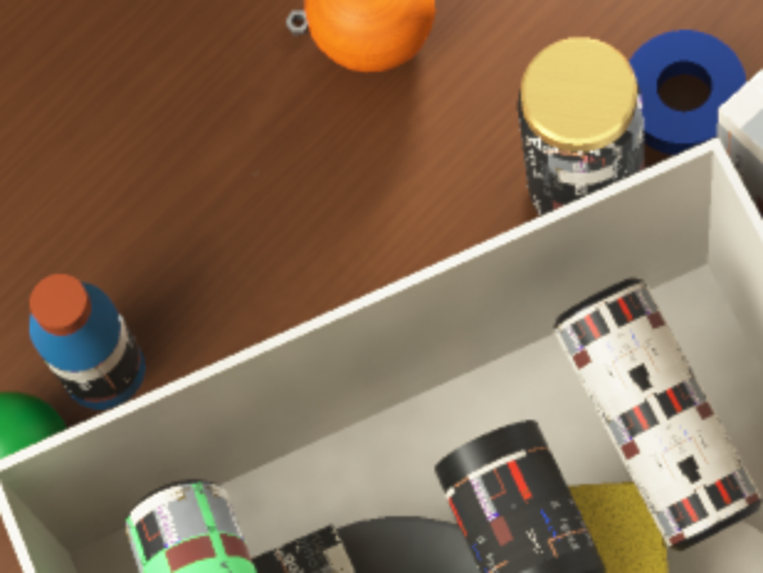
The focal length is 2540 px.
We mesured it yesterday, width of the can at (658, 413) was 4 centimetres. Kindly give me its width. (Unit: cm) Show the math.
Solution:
True size ~ 4.0 cm, as given
No estimate is needed, so the answer is 4.0 cm.
